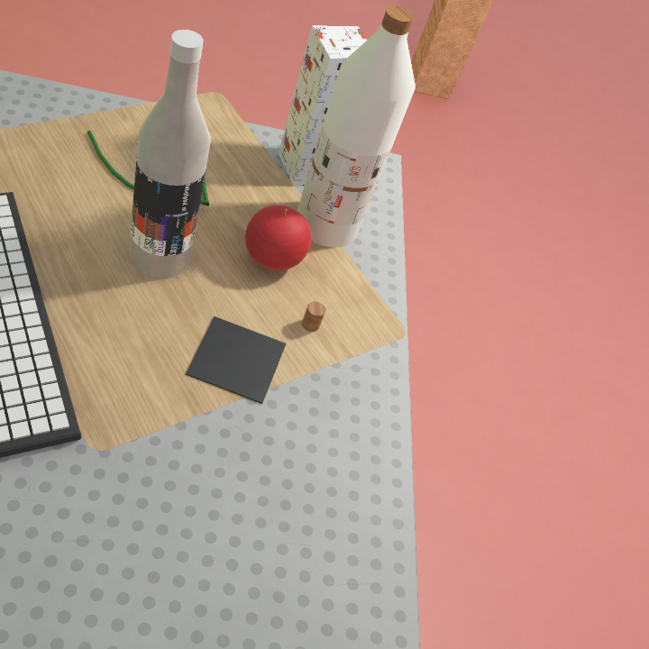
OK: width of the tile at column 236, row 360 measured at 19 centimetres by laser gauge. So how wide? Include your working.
True size ≈ 19.0 cm (given)
Answer: 19.0 cm
